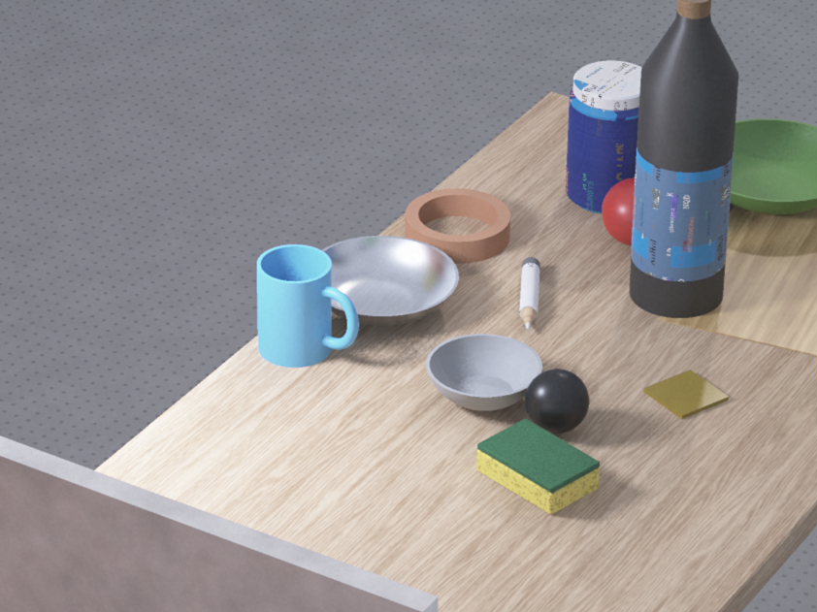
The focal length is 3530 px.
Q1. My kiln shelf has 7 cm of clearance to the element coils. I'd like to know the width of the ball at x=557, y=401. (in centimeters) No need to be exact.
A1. 6

